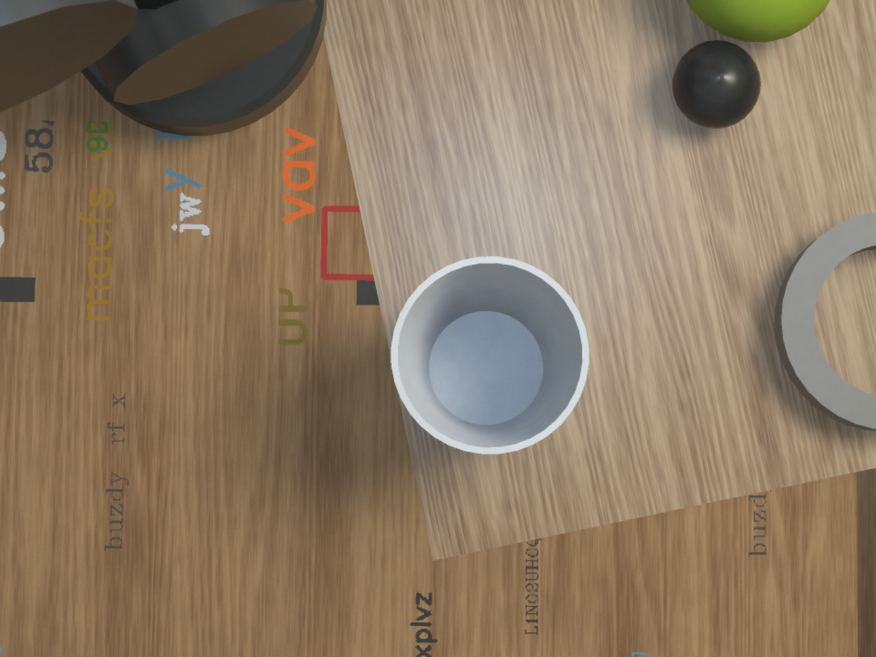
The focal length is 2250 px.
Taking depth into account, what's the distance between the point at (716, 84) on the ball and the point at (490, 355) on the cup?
It's about 0.175 m.
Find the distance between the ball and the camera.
1.102 m or so.
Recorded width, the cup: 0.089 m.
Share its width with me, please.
0.089 m wide.
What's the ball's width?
0.043 m
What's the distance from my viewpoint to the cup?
The depth is 1.126 m.
